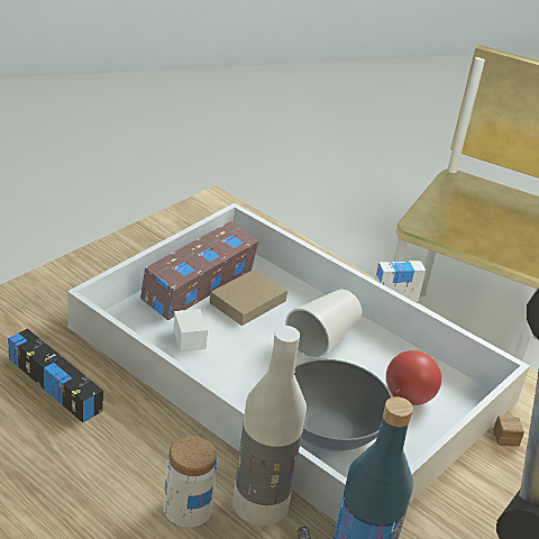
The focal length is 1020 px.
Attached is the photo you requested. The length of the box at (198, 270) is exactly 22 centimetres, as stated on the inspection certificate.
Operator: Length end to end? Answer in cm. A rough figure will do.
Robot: 22 centimetres
